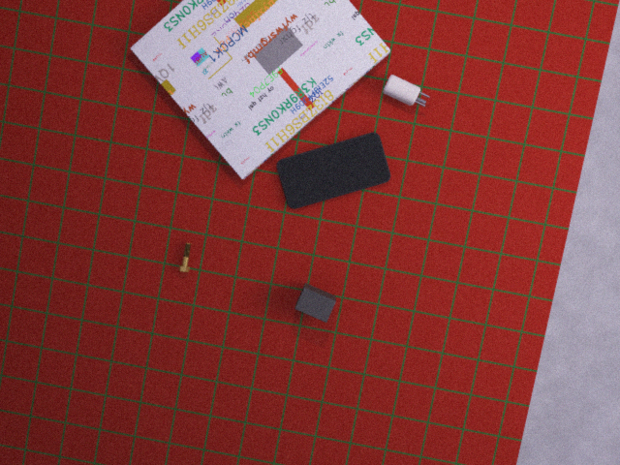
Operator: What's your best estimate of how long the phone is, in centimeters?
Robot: 14.5 centimetres
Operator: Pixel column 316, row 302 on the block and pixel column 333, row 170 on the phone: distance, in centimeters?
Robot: 17.9 centimetres
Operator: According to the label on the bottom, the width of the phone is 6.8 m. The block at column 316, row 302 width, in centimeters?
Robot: 4.6 centimetres
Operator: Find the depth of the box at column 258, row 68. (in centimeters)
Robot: 82.7 centimetres
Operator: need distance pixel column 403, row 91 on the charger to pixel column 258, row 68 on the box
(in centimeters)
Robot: 19.4 centimetres
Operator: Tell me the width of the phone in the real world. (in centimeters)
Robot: 6.8 m can't be right. It looks like about 6.8 centimetres.
